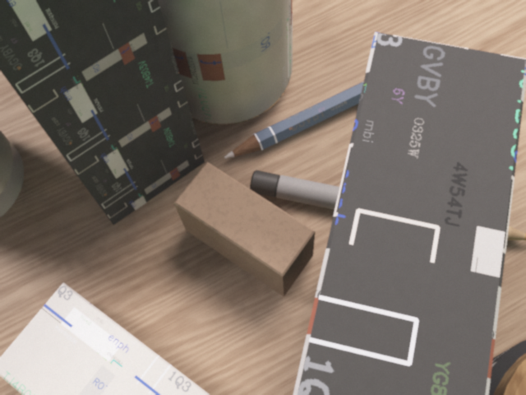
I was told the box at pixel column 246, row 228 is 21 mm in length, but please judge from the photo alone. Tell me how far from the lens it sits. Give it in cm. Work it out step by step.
True size ≈ 6.7 cm
Opposite edges: (187, 187), (304, 267)
Apparent size = √((304 - 187)² + (267 - 187)²) = 142 px
Focal length ≈ 660 px
Distance = focal length · true size / apparent size = 660 · 6.7 / 142 = 31.1 cm
